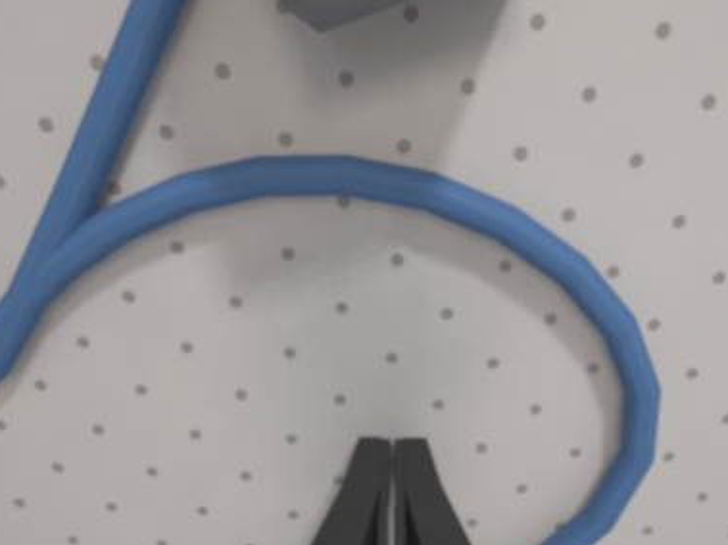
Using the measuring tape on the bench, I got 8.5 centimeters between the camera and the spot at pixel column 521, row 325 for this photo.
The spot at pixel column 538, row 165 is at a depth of 7.8 centimeters.
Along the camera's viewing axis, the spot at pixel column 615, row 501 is 8.7 centimeters out.
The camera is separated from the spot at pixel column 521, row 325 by 8.5 centimeters.
